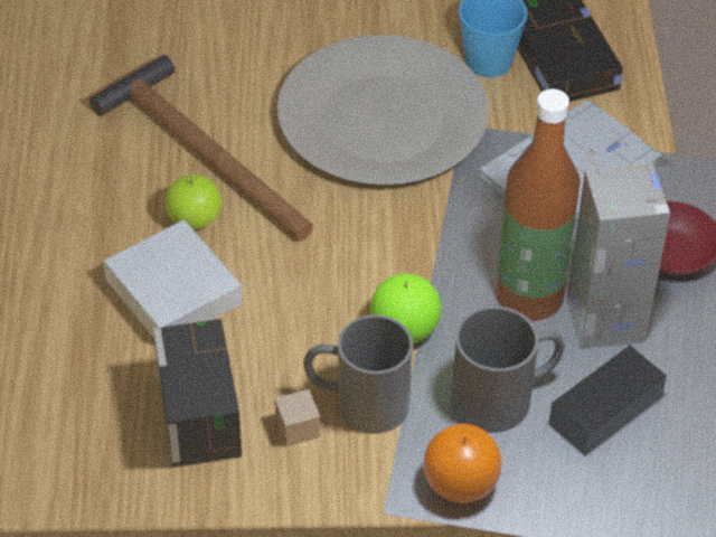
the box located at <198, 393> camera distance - 1.98 meters
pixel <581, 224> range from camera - 2.05 meters
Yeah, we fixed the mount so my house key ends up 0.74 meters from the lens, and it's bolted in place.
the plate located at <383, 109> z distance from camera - 2.35 meters
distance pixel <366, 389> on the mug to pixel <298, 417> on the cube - 0.08 meters
